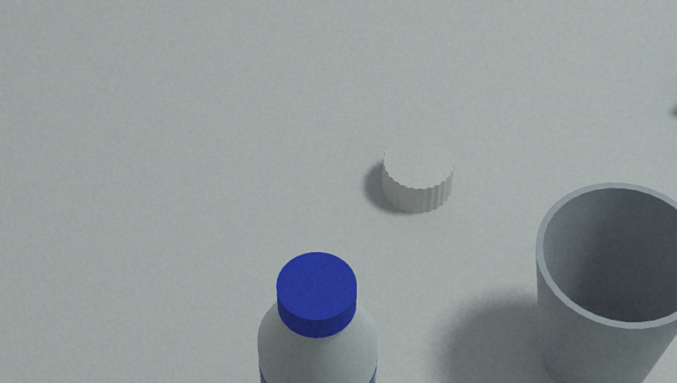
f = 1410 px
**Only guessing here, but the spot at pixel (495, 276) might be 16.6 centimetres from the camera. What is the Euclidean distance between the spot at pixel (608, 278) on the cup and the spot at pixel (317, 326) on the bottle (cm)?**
Roughly 18.6 centimetres

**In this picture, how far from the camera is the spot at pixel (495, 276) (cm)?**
Roughly 67.7 centimetres

